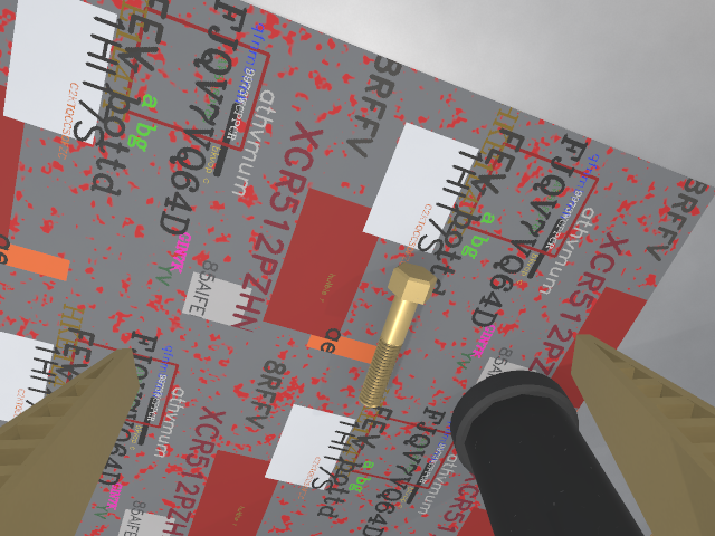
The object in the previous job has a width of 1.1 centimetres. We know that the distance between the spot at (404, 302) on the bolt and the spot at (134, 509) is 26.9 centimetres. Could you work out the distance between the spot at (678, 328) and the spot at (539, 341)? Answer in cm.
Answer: 10.2 centimetres.
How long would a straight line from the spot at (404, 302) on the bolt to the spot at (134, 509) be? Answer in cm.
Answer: 26.9 centimetres.
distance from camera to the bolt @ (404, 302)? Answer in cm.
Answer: 36 centimetres.
